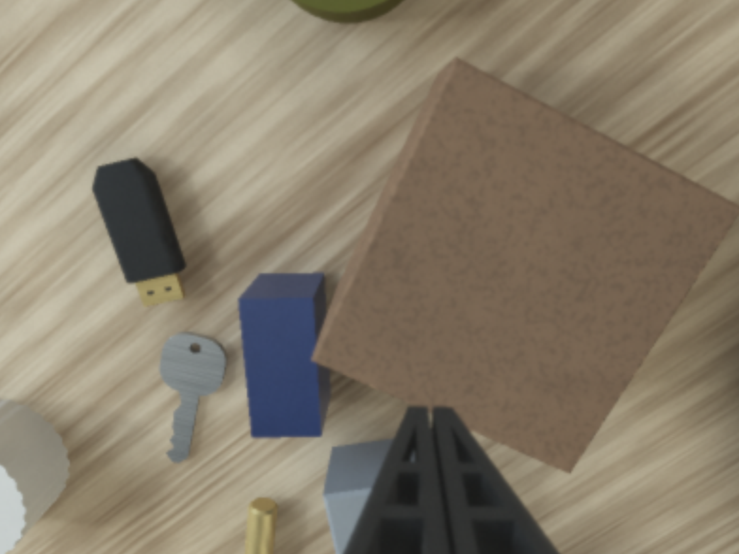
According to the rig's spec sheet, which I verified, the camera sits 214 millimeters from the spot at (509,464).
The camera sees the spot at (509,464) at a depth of 214 millimeters.
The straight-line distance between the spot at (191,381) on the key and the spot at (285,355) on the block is 49 millimeters.
